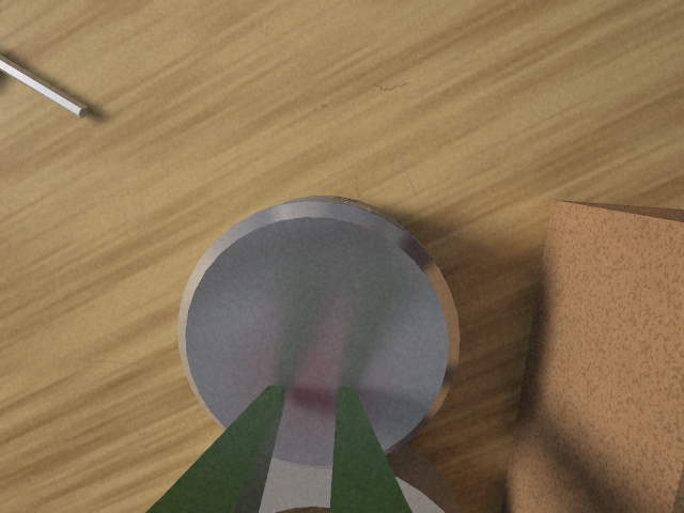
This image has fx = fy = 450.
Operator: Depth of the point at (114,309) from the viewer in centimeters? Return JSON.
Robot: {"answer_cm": 16.9}
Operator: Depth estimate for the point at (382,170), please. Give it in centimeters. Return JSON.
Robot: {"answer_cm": 15.3}
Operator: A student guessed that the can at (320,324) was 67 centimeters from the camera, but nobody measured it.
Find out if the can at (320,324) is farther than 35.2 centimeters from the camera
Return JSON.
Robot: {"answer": false}
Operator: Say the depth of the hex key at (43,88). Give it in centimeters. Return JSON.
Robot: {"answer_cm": 15}
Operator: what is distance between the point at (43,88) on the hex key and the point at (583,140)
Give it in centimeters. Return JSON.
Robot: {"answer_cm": 18.1}
